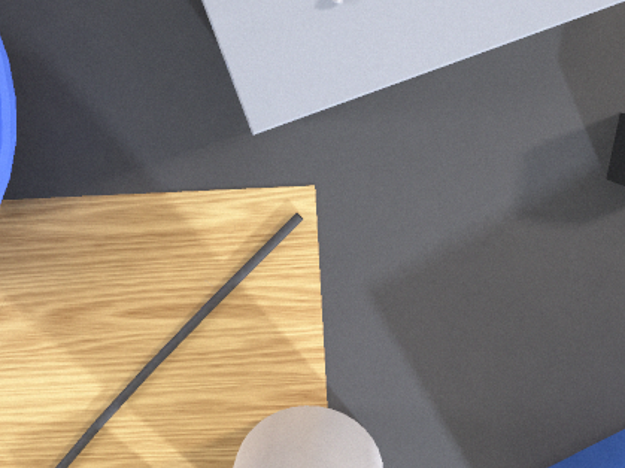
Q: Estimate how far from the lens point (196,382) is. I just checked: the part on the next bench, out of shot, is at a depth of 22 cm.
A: Close to 36.4 cm.
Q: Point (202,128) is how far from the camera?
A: It's about 34.2 cm away.
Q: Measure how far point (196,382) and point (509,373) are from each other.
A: About 14.8 cm apart.
